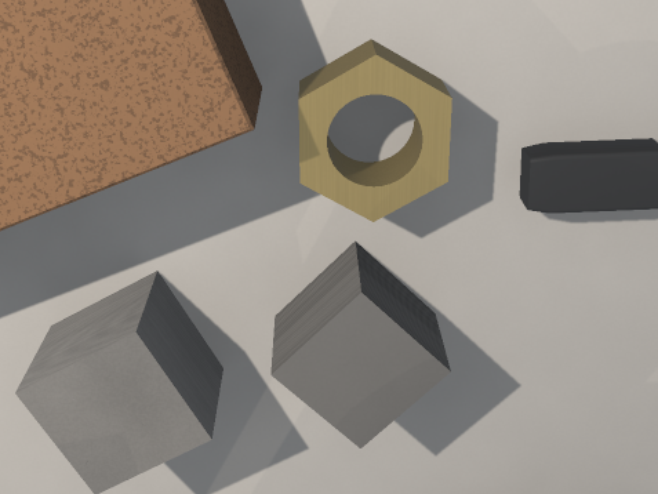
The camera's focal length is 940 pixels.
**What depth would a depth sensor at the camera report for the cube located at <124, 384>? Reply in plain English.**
Seen from the camera, the cube located at <124, 384> lies at a depth of 0.247m.

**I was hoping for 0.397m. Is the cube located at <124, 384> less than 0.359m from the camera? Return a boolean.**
True

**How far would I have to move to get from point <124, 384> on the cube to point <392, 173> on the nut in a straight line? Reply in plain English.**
Measured in 3D, the distance from point <124, 384> on the cube to point <392, 173> on the nut is 0.09m.

